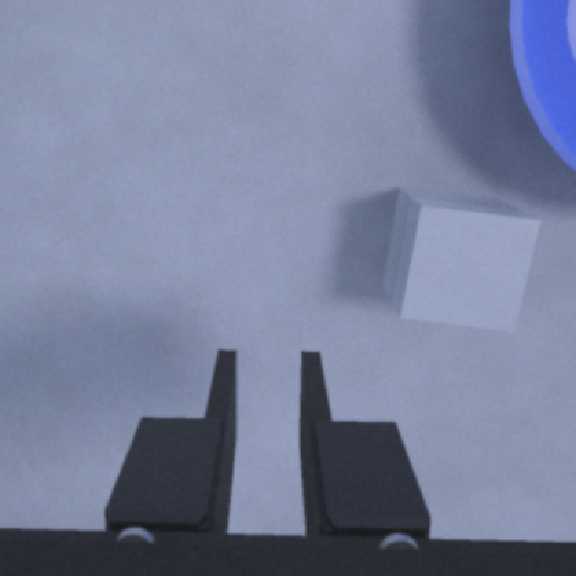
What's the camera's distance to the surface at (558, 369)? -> Around 23.1 cm
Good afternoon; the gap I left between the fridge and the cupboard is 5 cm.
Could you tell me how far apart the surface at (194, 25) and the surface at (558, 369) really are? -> Around 17 cm
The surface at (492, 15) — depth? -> Around 19.5 cm
